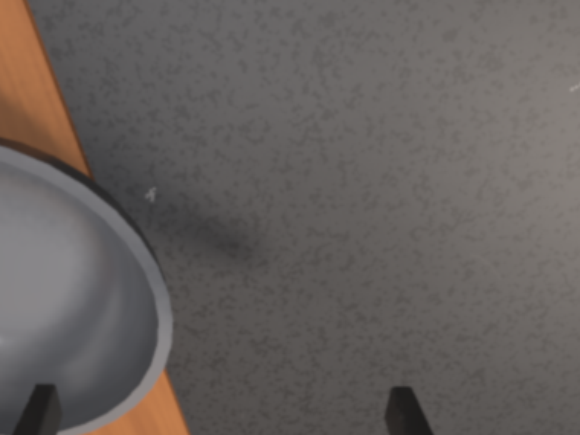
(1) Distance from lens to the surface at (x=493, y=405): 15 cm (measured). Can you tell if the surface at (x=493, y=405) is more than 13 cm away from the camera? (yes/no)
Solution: yes
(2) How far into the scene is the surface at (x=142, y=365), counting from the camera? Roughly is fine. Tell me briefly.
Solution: The depth is 11 cm.
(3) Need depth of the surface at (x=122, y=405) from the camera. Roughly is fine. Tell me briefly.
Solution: Depth: 11 cm.
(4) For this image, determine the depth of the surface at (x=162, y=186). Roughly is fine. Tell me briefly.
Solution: The depth is 11 cm.
